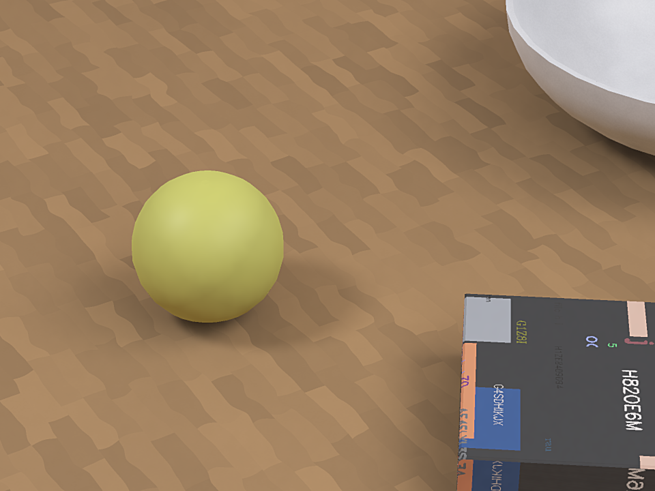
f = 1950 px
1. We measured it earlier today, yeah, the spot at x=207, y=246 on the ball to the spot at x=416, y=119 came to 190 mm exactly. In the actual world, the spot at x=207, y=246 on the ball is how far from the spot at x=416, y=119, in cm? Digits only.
19
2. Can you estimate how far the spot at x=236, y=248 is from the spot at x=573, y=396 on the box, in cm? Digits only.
13.4
